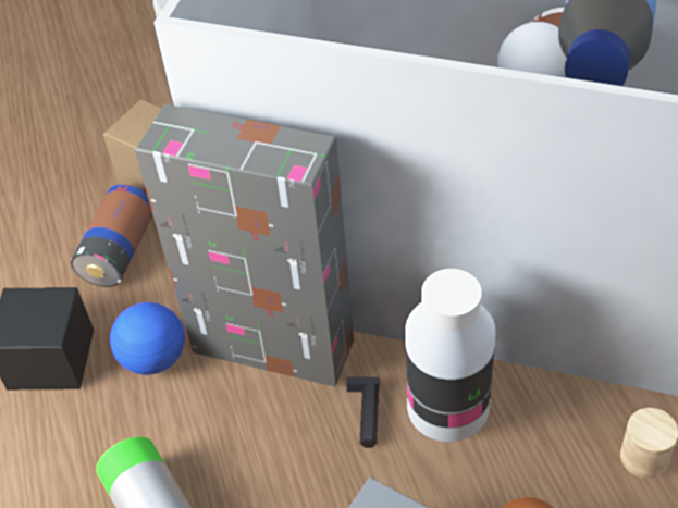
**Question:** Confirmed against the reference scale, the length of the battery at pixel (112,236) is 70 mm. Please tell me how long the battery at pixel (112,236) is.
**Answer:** 70 mm.

